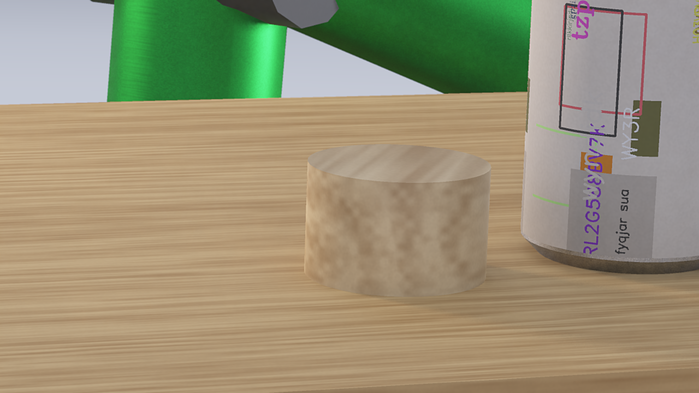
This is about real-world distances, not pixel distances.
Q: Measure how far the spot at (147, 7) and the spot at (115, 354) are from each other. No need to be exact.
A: 40 cm
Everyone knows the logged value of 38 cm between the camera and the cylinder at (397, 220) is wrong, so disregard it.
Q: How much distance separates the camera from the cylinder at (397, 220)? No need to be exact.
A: 63 cm
